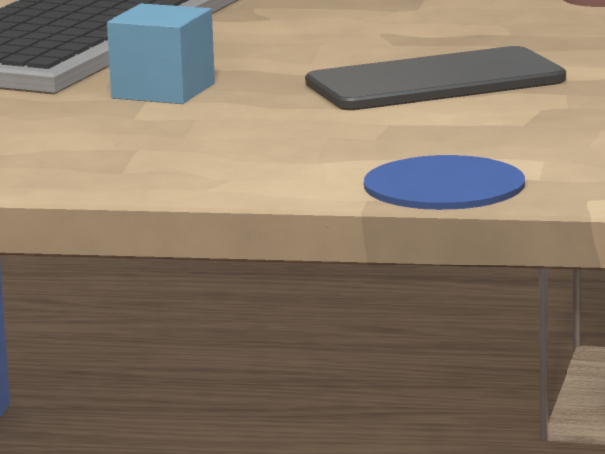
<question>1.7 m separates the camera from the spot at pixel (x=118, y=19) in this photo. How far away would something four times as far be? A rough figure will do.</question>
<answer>That comes to 6.8 m.</answer>
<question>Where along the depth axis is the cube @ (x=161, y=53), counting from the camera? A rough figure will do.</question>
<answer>The distance between the lens and the cube @ (x=161, y=53) is 1.7 m.</answer>
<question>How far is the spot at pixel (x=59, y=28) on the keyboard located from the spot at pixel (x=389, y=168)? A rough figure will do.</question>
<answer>The vector from the spot at pixel (x=59, y=28) on the keyboard to the spot at pixel (x=389, y=168) has a length of 0.4 m.</answer>
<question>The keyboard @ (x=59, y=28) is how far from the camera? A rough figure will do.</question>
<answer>Measured from the camera, the keyboard @ (x=59, y=28) is 1.8 m away.</answer>
